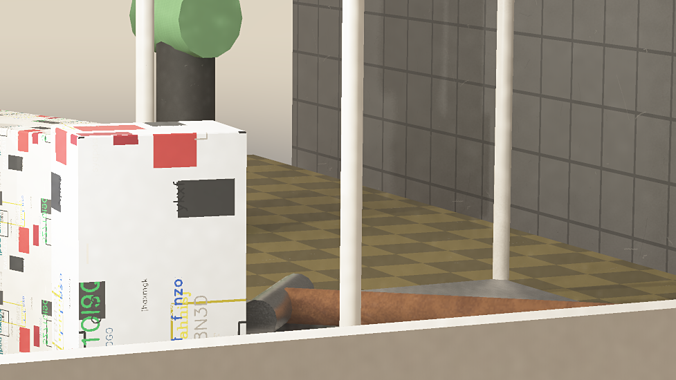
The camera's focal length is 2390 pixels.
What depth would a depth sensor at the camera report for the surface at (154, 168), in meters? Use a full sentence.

Seen from the camera, the surface at (154, 168) lies at a depth of 1.39 m.

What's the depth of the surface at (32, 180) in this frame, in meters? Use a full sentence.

The distance from the camera to the surface at (32, 180) is 1.5 m.

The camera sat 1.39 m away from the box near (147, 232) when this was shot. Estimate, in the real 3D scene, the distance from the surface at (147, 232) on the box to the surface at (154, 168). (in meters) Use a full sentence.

The surface at (147, 232) on the box and the surface at (154, 168) are 0.04 m apart.

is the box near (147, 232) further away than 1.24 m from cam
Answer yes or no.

yes

